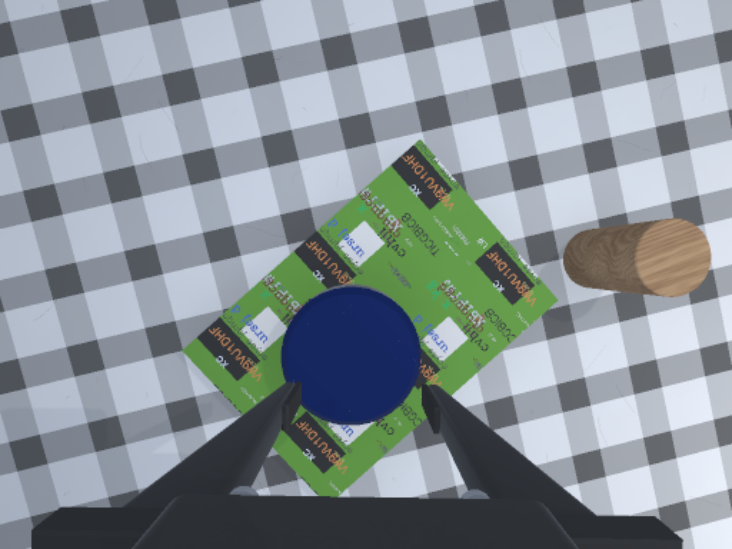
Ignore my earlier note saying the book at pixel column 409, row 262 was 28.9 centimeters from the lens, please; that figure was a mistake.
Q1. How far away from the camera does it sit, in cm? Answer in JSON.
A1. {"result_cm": 24.5}

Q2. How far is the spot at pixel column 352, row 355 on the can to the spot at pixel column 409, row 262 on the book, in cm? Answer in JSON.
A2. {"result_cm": 7.6}

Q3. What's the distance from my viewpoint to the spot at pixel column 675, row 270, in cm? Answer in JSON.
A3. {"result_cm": 20.1}

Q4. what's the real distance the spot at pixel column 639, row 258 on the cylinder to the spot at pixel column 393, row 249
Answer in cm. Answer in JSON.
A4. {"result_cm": 14.3}

